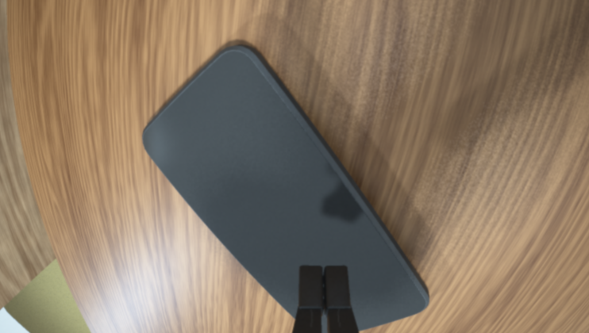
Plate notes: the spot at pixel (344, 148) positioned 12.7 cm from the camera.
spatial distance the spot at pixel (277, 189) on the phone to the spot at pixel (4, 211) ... 57.5 cm
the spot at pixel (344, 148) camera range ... 12.7 cm
